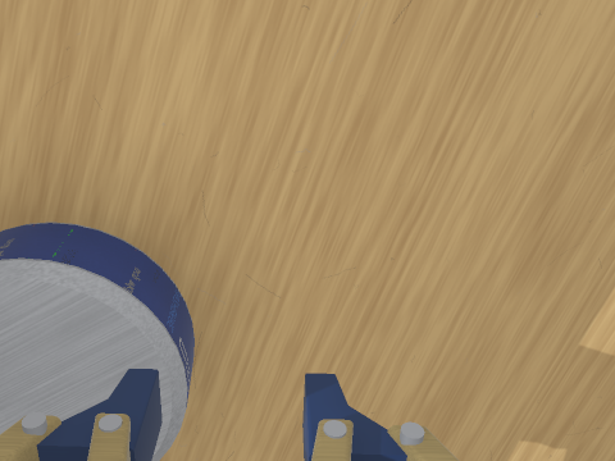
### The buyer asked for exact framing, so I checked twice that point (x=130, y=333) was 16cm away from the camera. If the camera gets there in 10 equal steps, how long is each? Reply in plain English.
That comes to 1.6cm.

